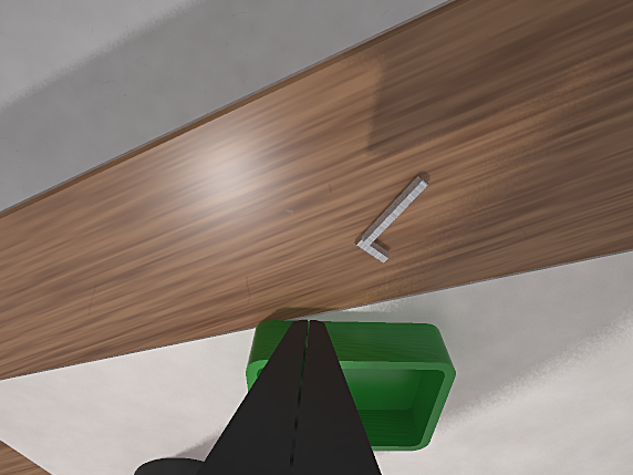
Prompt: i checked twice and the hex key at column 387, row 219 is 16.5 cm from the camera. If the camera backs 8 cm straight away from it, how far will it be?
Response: 24.5 cm.

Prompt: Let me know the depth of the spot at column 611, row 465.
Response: 29.9 cm.

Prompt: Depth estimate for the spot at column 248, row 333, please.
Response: 21.4 cm.

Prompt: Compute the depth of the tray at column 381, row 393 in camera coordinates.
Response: 24 cm.

